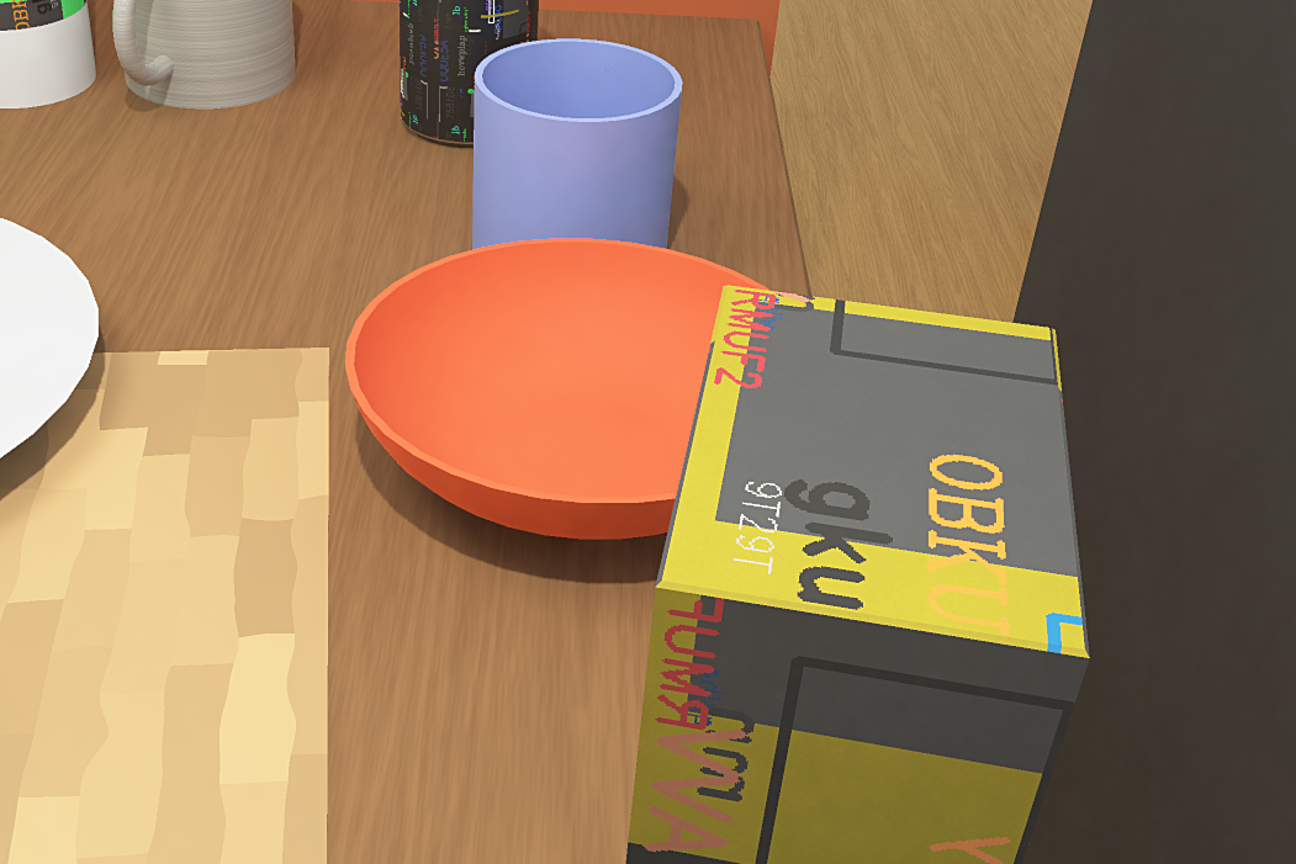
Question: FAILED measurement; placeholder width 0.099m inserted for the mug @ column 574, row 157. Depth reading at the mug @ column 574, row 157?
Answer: 0.625m

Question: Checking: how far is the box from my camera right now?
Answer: 0.236m

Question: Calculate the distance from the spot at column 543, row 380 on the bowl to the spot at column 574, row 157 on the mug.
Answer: 0.091m

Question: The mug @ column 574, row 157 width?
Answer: 0.081m

